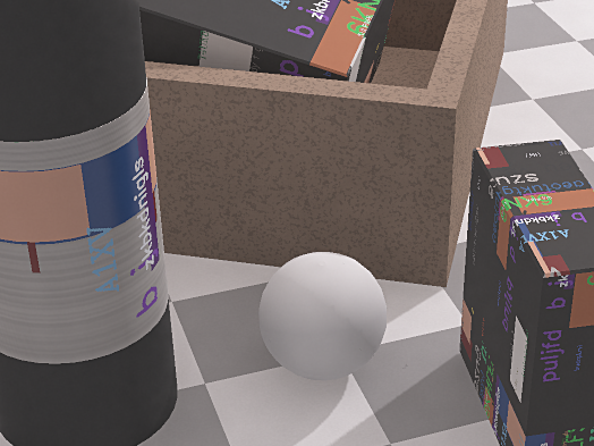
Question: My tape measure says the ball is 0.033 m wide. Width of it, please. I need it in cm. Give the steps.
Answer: Actual size = 3.3 cm (from the question)
No estimate is needed, so the answer is 3.3 cm.
